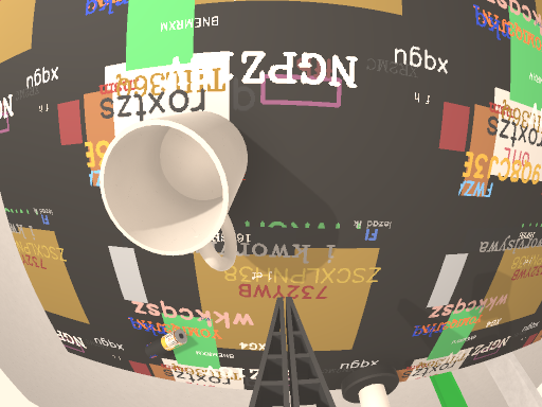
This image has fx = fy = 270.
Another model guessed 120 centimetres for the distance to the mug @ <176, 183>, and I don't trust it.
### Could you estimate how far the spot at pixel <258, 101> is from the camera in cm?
Approximately 21.2 centimetres.

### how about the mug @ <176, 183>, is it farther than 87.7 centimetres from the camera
Nope.

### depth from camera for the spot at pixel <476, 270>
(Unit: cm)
Approximately 26.8 centimetres.

